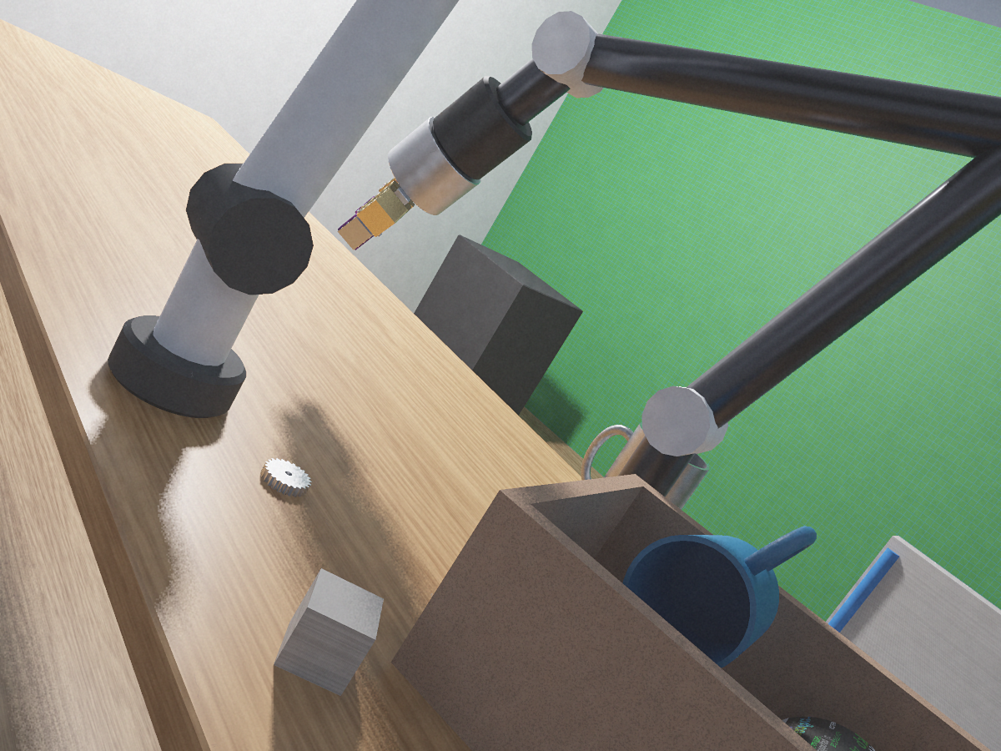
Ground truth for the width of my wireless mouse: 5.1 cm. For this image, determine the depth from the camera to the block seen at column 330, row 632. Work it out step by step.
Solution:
Physical span: about 4.1 cm
Opposite edges: (294, 615), (368, 651)
Apparent span = sqrt((368 - 294)^2 + (651 - 615)^2) = 82 px
Focal length: about 830 px
Depth = focal length * physical span / apparent span = 830 * 4.1 / 82 = 41.5 cm
